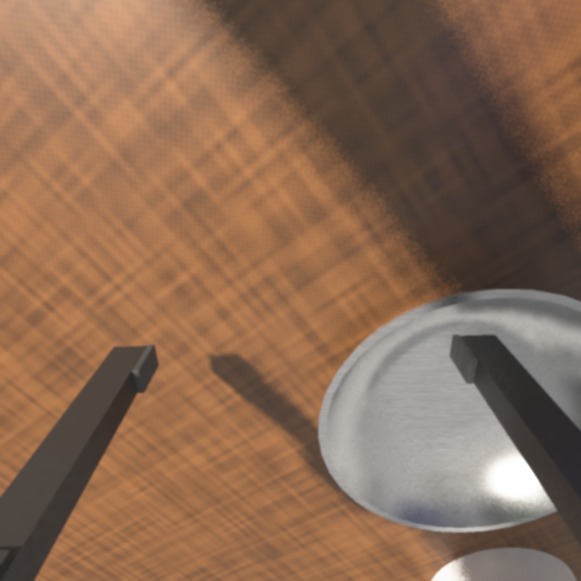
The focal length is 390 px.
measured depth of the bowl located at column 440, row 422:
7 in
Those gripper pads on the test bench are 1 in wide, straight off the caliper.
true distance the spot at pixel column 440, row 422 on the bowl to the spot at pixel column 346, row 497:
3 in
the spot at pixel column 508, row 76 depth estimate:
5 in
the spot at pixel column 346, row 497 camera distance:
9 in
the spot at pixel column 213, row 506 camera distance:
9 in
